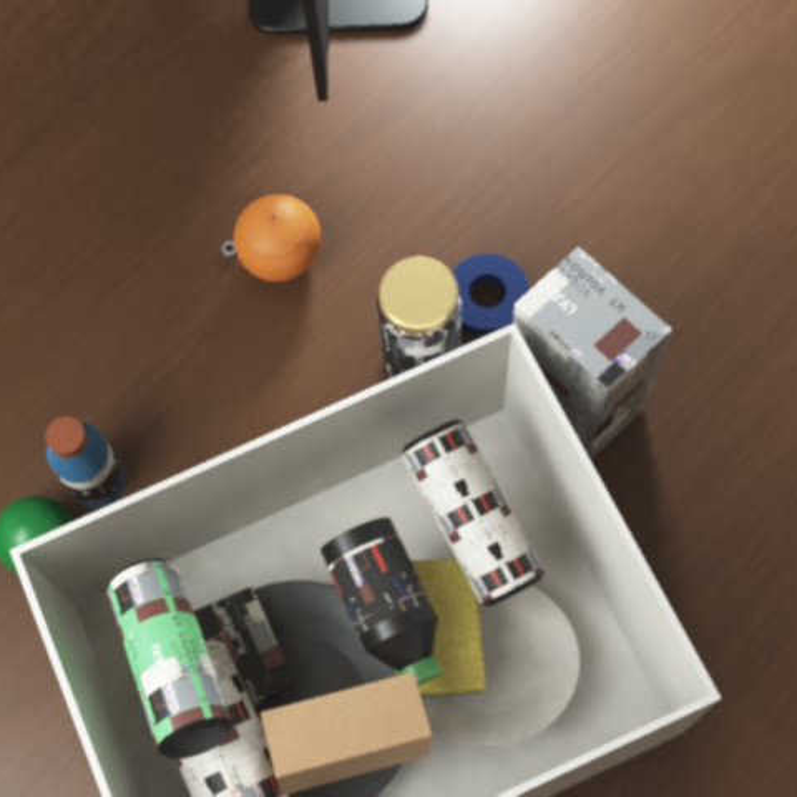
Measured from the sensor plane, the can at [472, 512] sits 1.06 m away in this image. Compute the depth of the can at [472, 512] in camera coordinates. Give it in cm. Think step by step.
Depth = 106.0 cm (given)
There's nothing to calculate: the depth is 106.0 cm.
